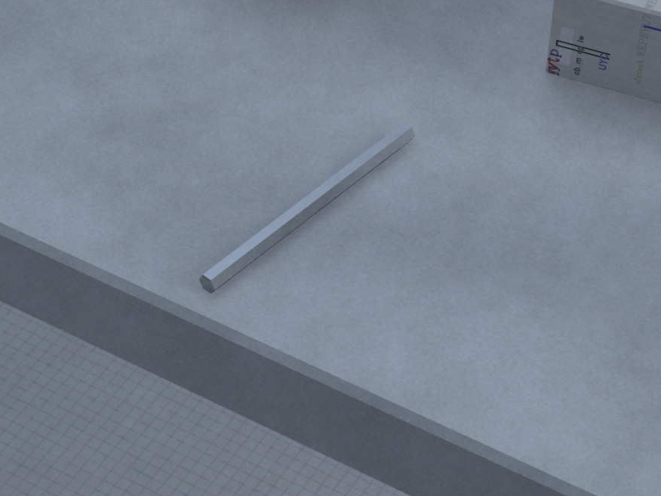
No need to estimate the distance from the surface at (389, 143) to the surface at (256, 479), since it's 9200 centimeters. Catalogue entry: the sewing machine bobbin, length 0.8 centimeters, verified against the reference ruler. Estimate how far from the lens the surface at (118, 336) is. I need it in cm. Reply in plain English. The depth is 51 centimeters.
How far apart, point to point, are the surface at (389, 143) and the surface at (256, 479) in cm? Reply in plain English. Roughly 103.7 centimeters. The 9200 centimeters figure must have the wrong number or unit.
